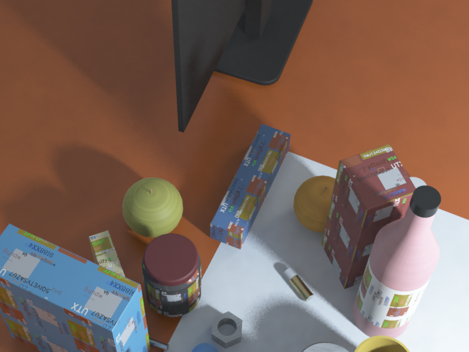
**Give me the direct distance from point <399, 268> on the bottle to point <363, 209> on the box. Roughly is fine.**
8 cm

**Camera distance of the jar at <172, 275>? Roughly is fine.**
110 cm

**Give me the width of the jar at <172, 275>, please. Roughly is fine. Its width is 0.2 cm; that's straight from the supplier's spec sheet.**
0.2 cm can't be right. It looks like about 7 cm.

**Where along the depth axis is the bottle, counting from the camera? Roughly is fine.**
101 cm

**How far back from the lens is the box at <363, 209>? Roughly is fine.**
104 cm

